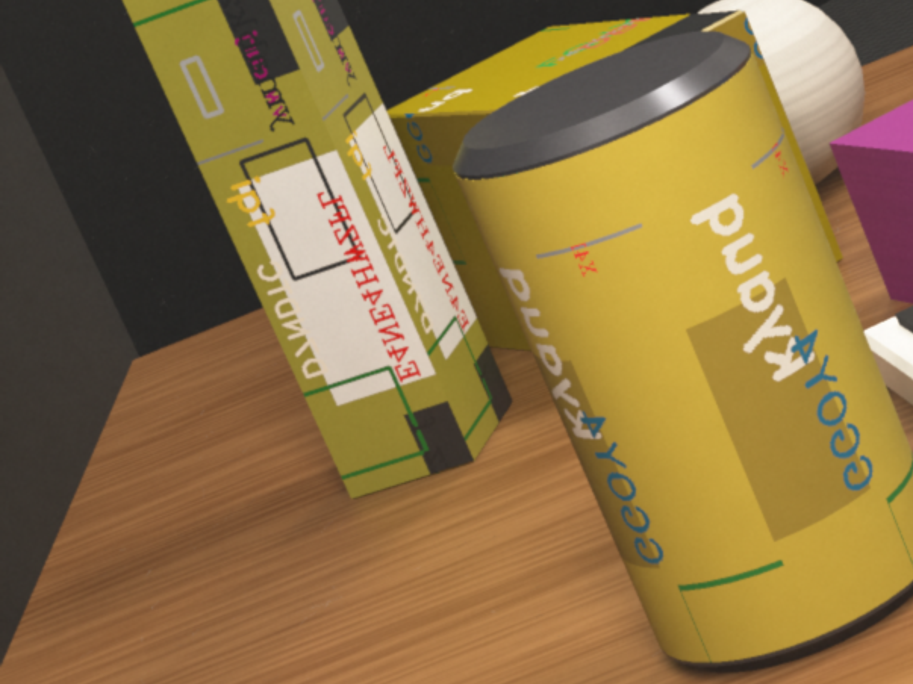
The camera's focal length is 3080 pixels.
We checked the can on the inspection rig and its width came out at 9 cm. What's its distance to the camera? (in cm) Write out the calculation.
Real span = 9.0 cm (from the question)
Endpoints: (559, 415), (850, 299)
Span in the image = sqrt((850 - 559)**2 + (415 - 299)**2) = 313 px
Depth = focal length * real span / span in the image = 3080 * 9.0 / 313 = 88.6 cm
